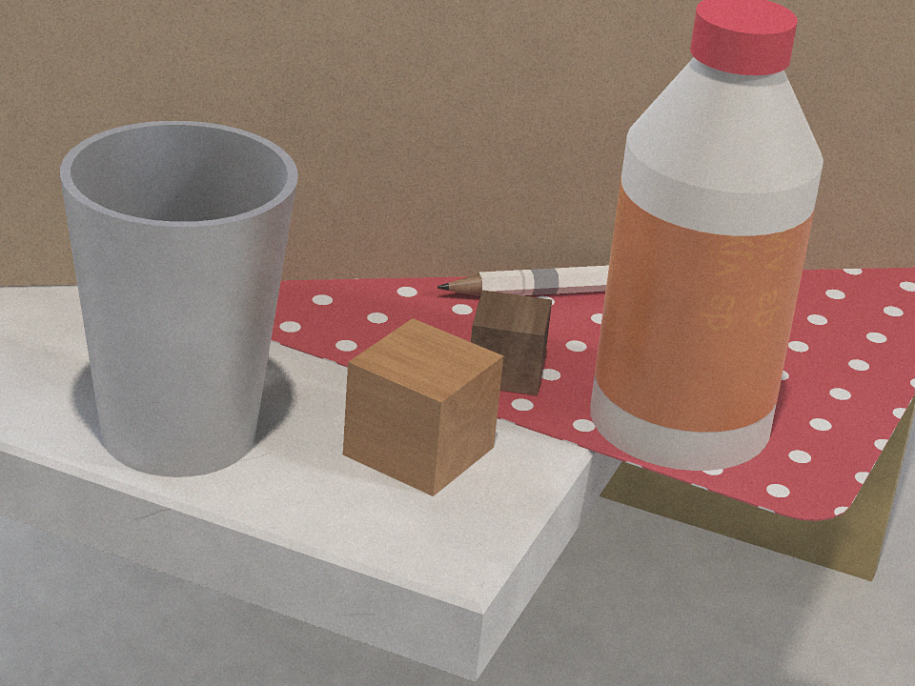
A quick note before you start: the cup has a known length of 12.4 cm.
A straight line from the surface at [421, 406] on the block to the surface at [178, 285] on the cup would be 9.7 cm long.
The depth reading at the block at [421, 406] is 67.3 cm.
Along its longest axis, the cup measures 12.4 cm.
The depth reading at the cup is 63.5 cm.
